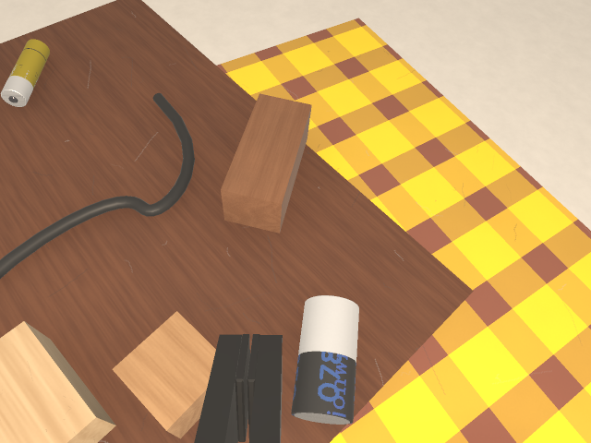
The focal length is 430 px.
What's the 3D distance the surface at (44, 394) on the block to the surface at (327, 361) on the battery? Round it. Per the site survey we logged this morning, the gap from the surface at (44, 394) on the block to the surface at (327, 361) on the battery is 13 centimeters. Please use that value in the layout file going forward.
13 centimeters
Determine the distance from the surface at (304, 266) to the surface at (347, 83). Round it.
18 centimeters
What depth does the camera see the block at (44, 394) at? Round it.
19 centimeters
